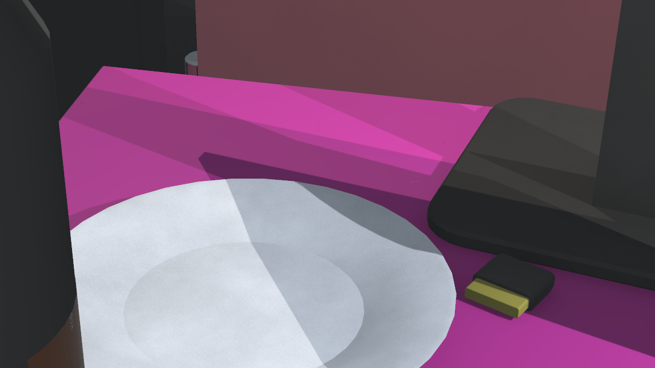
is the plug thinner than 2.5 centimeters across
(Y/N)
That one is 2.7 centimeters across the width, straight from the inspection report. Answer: N
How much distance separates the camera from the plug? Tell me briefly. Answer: That's 49.5 centimeters.
